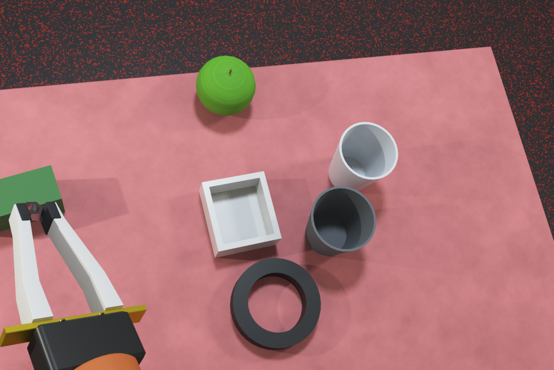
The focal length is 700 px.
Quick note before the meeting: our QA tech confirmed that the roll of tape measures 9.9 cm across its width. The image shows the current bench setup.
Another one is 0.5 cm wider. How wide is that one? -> 10.4 cm.
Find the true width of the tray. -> 7.7 cm.
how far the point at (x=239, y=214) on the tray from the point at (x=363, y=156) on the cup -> 17 cm.
